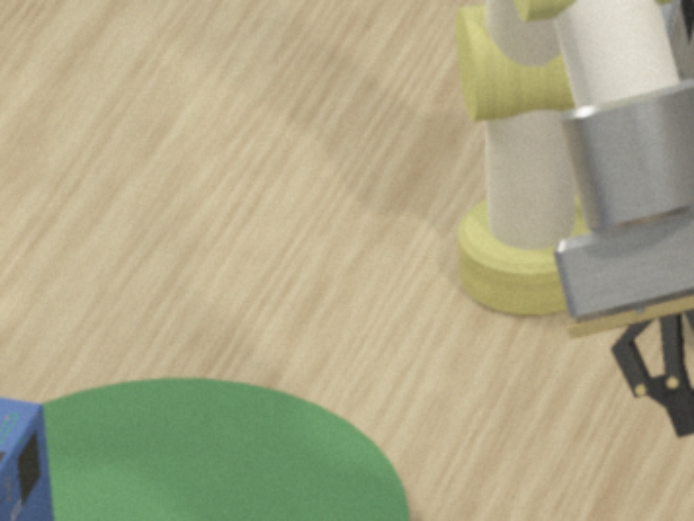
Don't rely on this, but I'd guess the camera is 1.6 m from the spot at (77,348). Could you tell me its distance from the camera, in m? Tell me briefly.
The camera is 2.72 m from the spot at (77,348).
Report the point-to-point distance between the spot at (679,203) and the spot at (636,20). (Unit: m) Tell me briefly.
~0.08 m
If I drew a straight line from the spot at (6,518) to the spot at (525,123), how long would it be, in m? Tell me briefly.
About 0.49 m, straight-line.
